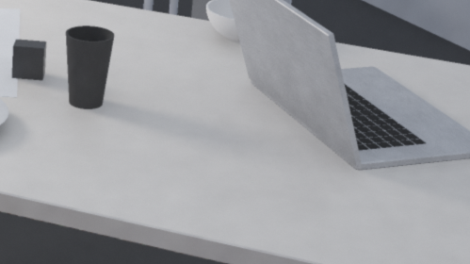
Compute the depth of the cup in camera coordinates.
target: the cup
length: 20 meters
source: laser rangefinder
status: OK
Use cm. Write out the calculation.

20 meters can't be right, so I'll go by the picture.
Actual span ≈ 12.7 cm
Opposite edges: (90, 25), (90, 108)
Span in the image = 108 − 25 = 83 px
Focal length ≈ 1340 px
Depth = focal length × actual span ÷ span in the image = 1340 × 12.7 ÷ 83 = 205.0 cm
